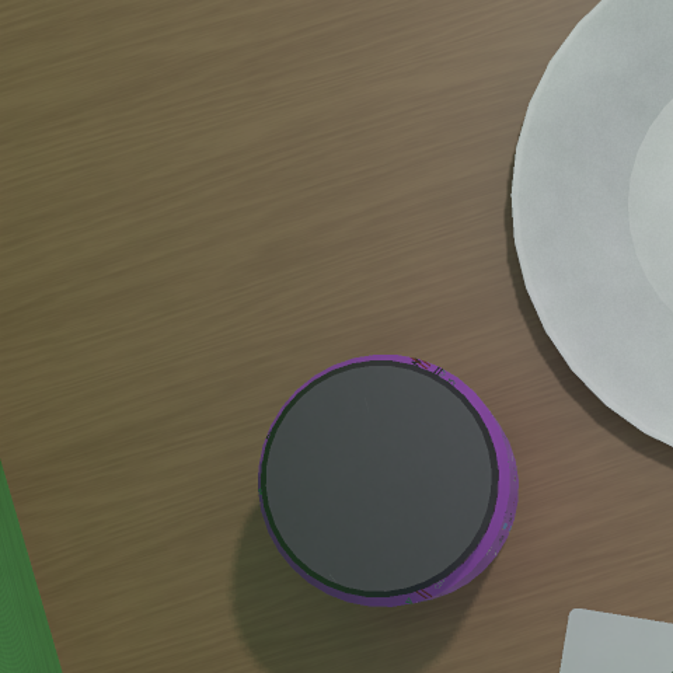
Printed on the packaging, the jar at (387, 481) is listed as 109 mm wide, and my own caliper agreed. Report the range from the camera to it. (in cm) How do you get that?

Physical size: about 10.9 cm (as stated)
Edge pixels: (266, 520), (507, 440)
Size in the image = sqrt((507 - 266)^2 + (520 - 440)^2) = 254 px
Focal length: about 2480 px
Depth = focal length * physical size / size in the image = 2480 * 10.9 / 254 = 106.4 cm
